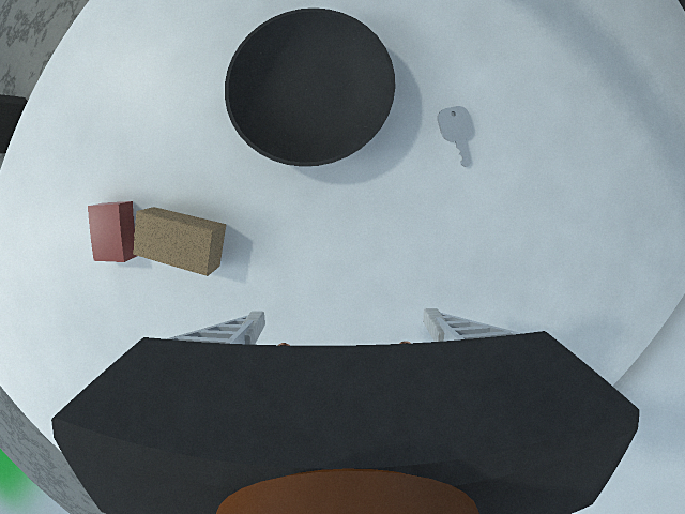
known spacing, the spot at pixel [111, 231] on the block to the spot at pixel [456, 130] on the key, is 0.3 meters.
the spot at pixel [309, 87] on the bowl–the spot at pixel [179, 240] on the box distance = 0.153 meters.
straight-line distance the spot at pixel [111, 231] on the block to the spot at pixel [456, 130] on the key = 0.3 meters.
